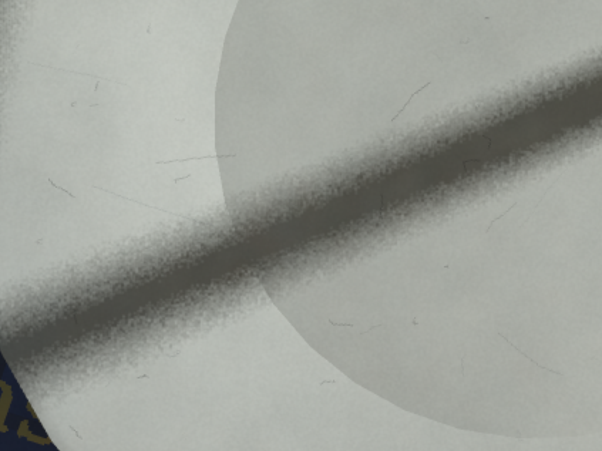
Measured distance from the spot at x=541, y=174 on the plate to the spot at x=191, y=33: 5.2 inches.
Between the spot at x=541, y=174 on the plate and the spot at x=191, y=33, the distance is 5.2 inches.
